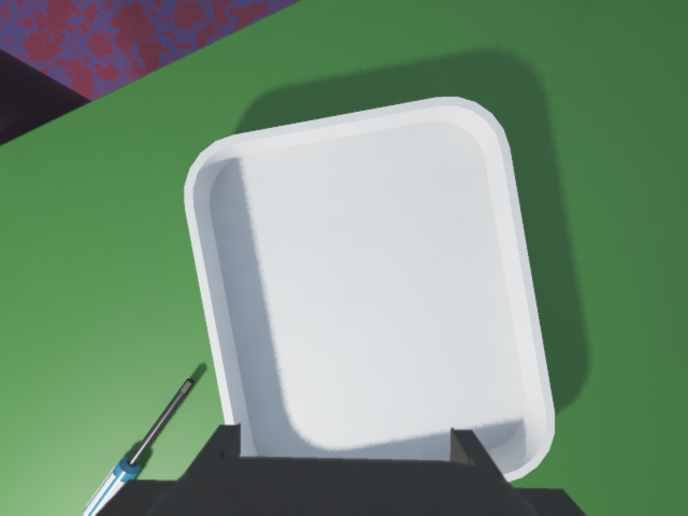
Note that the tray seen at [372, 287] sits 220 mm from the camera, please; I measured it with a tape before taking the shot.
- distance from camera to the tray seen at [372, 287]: 220 mm.
